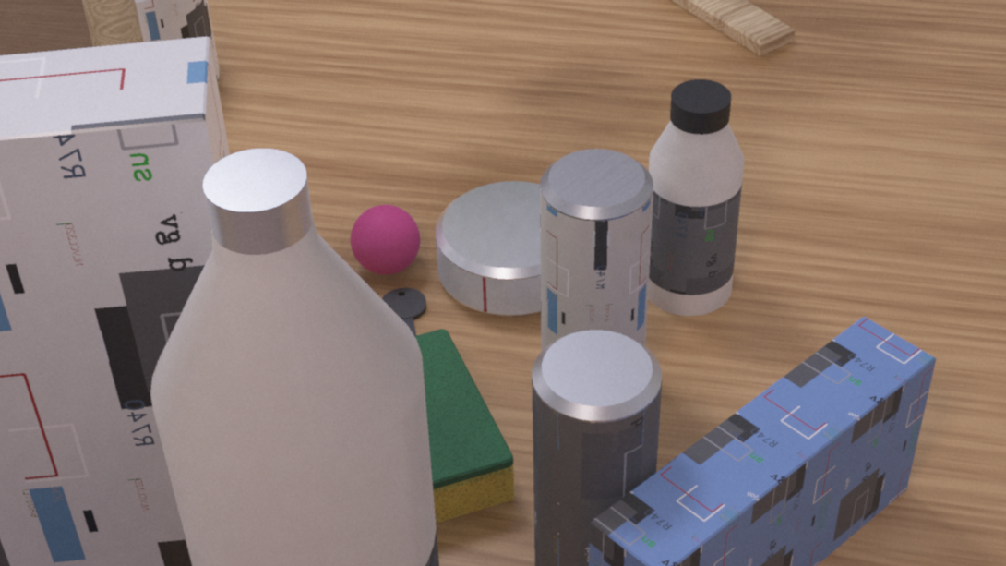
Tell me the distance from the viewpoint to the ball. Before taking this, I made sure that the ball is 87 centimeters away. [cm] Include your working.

Distance = 87.0 cm (as stated)
So the depth is 87.0 cm.
